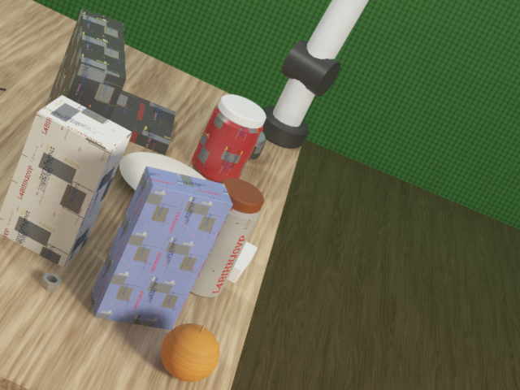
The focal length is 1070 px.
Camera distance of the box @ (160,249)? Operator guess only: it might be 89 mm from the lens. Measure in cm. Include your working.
Physical span ≈ 10.0 cm
Edge pixels: (117, 232), (200, 268)
Span in pixels = sqrt((200 - 117)^2 + (268 - 232)^2) = 90 px
Distance from the camera = focal length * physical span / span in pixels = 1070 * 10.0 / 90 = 118.9 cm
